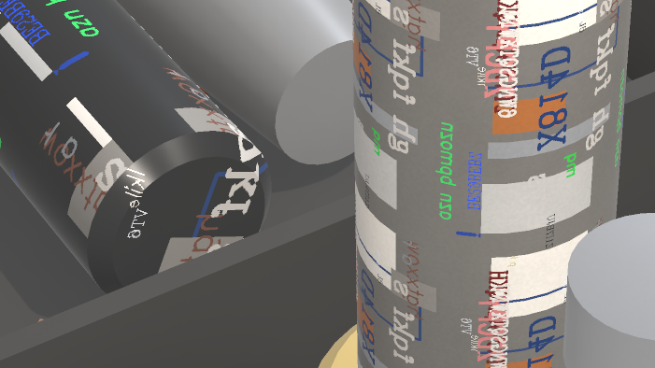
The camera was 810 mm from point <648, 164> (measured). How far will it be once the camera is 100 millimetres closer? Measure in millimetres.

710

